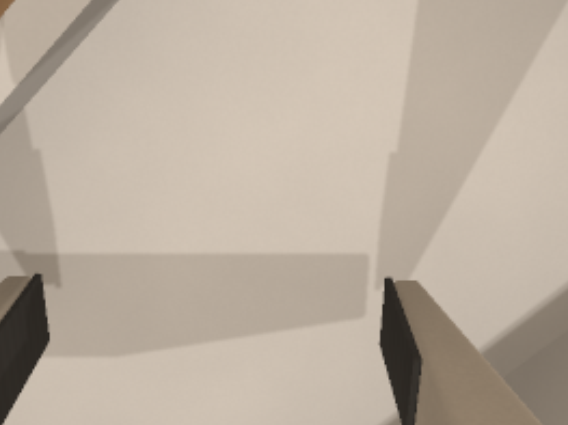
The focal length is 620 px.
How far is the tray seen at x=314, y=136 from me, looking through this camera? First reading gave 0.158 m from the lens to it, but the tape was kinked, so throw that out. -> 0.119 m
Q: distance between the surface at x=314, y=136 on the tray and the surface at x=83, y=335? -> 0.066 m
